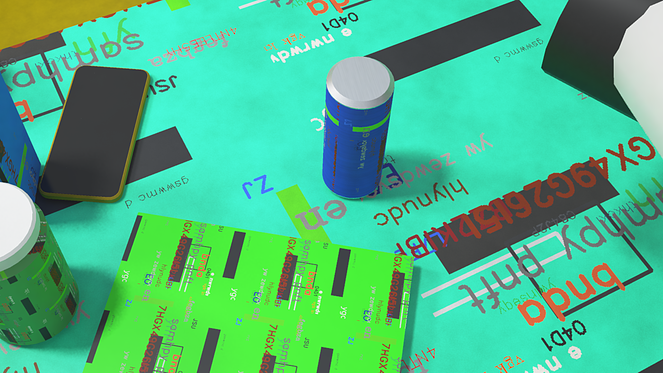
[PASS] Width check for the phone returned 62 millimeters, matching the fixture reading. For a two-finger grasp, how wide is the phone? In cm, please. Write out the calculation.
Real span: about 6.2 cm (given)
No estimate is needed, so the answer is 6.2 cm.
